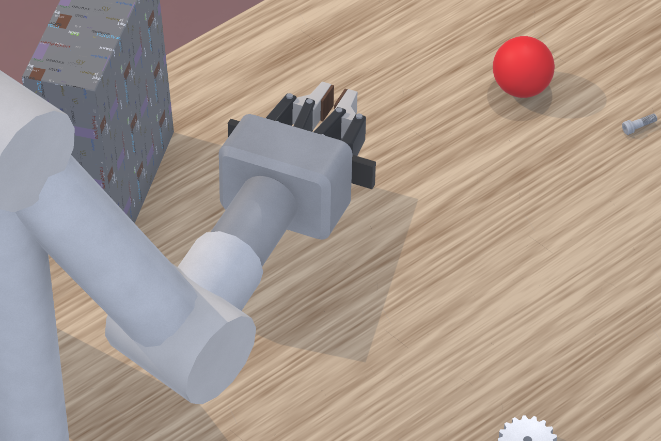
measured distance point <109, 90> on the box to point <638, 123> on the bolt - 0.5 m
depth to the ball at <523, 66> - 1.96 m
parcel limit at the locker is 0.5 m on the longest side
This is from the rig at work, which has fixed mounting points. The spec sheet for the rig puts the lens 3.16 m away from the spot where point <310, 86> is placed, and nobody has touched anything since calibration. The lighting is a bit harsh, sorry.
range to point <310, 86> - 3.16 m
